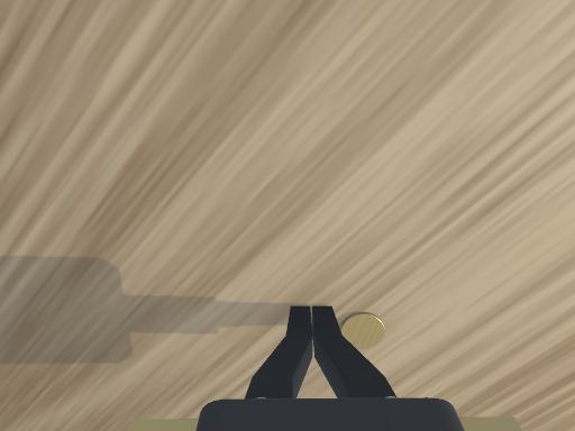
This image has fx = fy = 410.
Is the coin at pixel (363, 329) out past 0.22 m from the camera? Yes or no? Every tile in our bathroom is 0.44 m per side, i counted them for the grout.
No
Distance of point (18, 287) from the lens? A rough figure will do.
0.18 m
